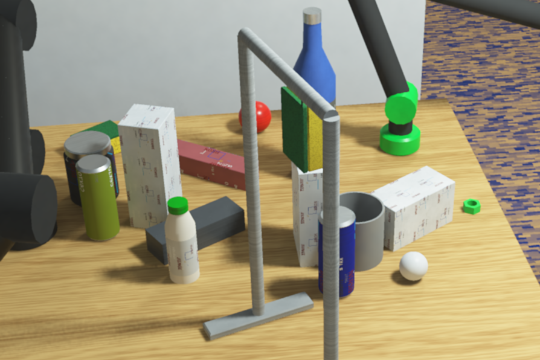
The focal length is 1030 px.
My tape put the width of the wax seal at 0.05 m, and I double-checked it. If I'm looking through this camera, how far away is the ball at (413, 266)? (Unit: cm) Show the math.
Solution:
Actual span ≈ 4.1 cm
Edge pixels: (399, 266), (427, 266)
Apparent span = 427 − 399 = 28 px
Depth = focal length × actual span / apparent span = 1030 × 4.1 / 28 = 150.8 cm
